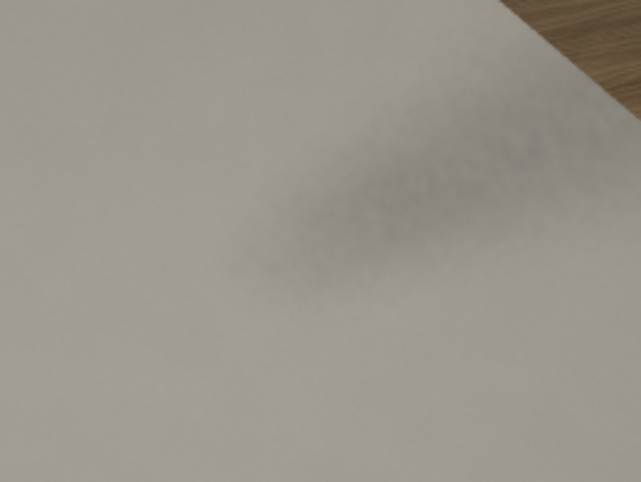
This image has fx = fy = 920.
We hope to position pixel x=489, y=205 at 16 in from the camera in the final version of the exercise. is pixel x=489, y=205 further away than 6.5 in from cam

no

